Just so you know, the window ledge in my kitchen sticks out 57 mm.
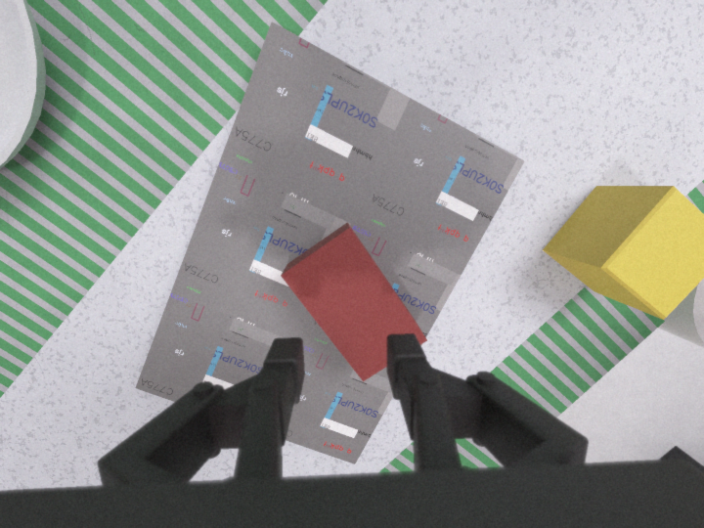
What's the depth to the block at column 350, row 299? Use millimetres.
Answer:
The depth of the block at column 350, row 299 is 159 mm.
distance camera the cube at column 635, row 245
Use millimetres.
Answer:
The range from the camera to the cube at column 635, row 245 is 148 mm.
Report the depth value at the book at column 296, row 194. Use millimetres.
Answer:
In camera coordinates, the book at column 296, row 194 has a depth of 170 mm.
